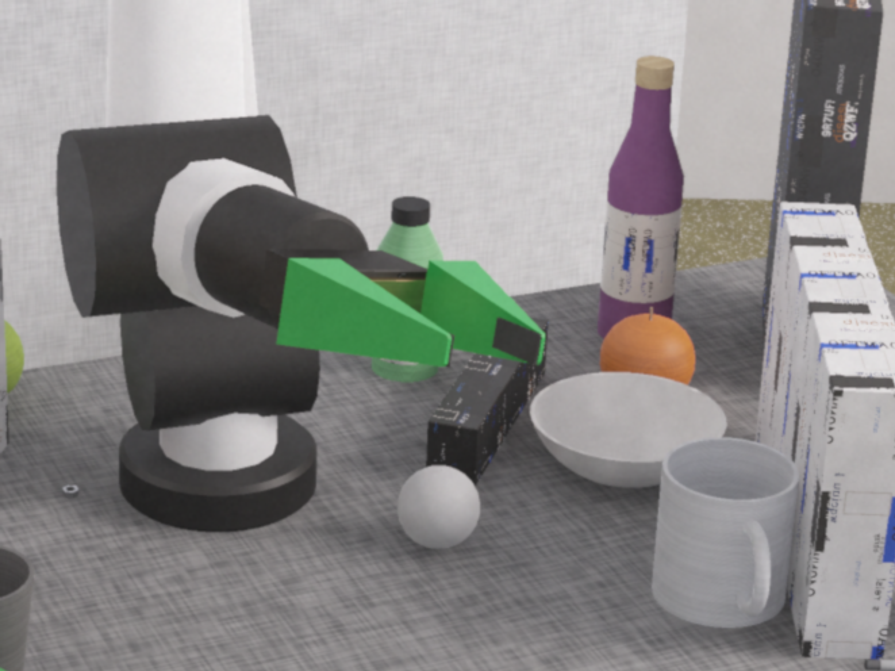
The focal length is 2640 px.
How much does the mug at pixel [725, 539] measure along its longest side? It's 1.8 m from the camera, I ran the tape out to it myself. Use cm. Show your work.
Depth ≈ 180.0 cm (given)
Edge pixels: (713, 625), (734, 438)
Size in pixels = sqrt((734 - 713)^2 + (625 - 438)^2) = 188 px
Real size = depth * size in pixels / focal length = 180.0 * 188 / 2640 = 12.8 cm
